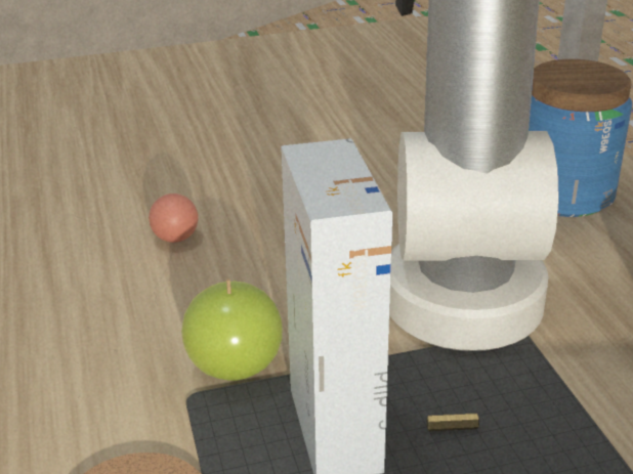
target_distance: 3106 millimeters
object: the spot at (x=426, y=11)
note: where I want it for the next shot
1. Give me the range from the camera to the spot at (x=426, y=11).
~3786 millimeters.
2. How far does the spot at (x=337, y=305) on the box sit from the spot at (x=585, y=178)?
~373 millimeters.
